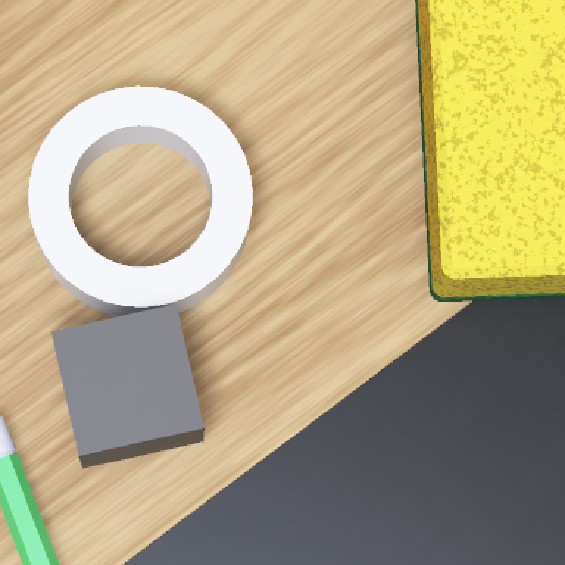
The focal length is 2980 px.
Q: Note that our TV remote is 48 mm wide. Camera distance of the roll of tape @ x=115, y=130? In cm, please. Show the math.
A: Real size ≈ 4.9 cm
Edges: (30, 206), (252, 194)
Size in the image = √((252 − 30)² + (206 − 194)²) = 222 px
Depth = focal length × real size ÷ size in the image = 2980 × 4.9 ÷ 222 = 65.8 cm
